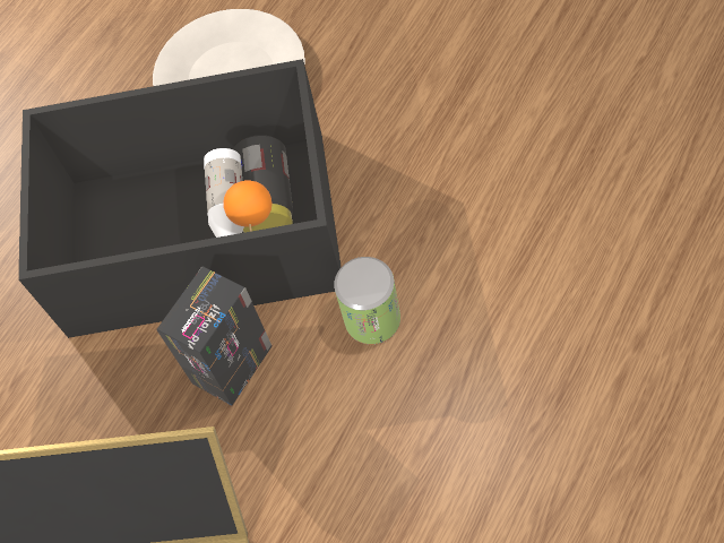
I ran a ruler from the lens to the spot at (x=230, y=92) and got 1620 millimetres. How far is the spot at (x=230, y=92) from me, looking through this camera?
1620 millimetres
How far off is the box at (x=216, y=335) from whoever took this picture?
1403 millimetres
